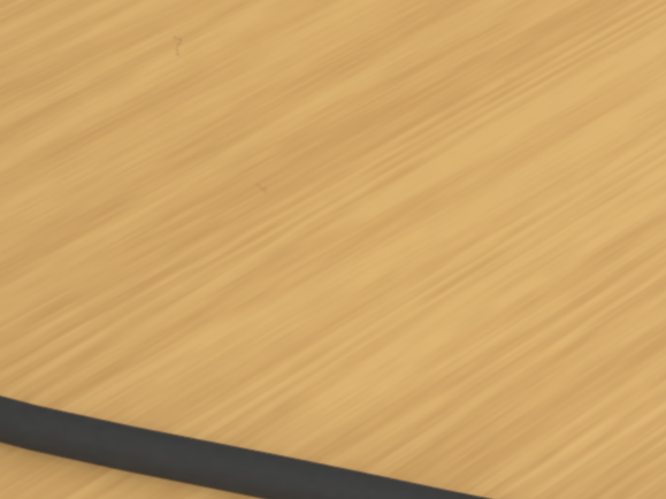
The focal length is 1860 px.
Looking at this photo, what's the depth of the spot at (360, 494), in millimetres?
193 millimeters.
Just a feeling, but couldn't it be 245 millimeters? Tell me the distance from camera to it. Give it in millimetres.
193 millimeters.
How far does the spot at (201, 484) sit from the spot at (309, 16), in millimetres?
73 millimeters.
